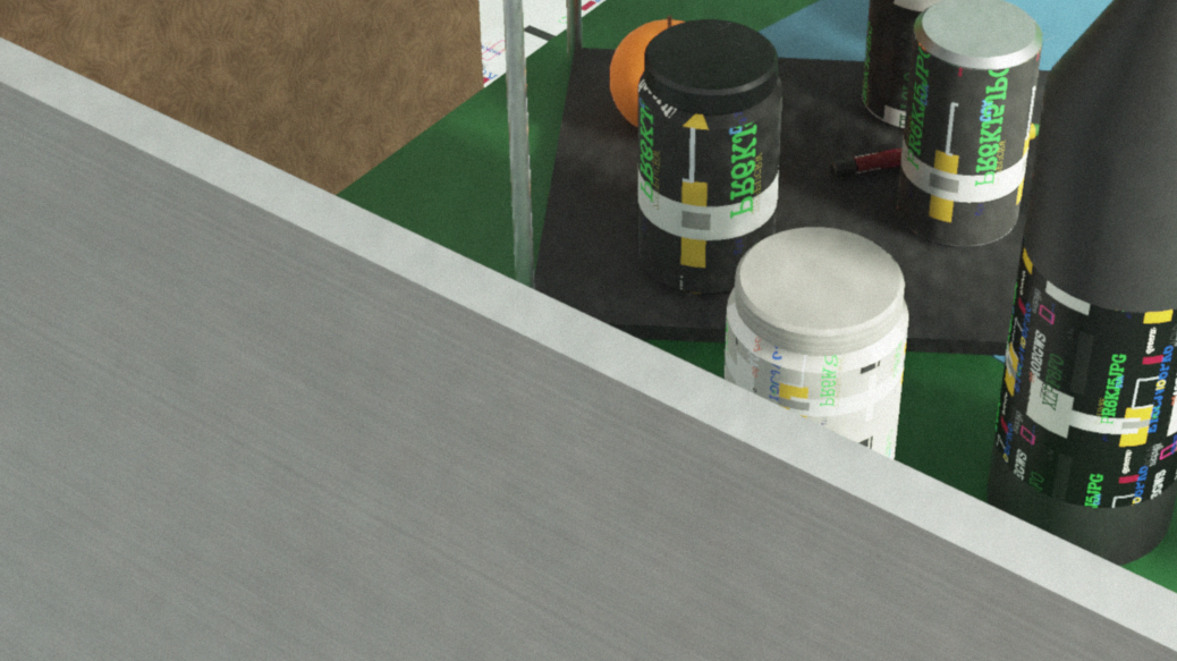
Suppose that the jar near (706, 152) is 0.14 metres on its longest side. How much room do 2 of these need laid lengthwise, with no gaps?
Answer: 0.28 metres
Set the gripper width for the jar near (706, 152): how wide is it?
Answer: ~0.069 metres
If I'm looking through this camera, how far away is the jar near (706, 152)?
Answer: ~1.044 metres
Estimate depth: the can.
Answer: ~1.091 metres
